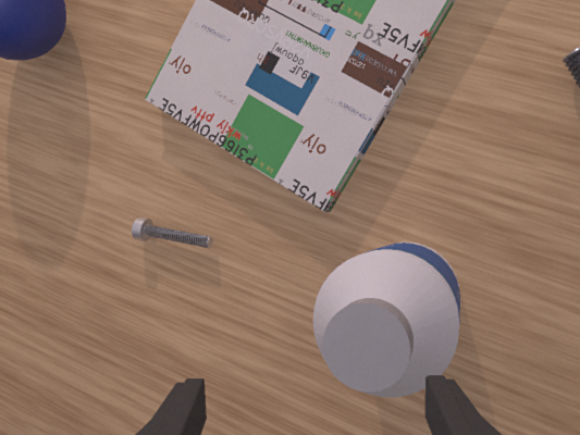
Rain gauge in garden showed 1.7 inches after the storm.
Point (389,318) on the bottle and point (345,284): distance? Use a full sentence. Point (389,318) on the bottle and point (345,284) are 1.4 inches apart.
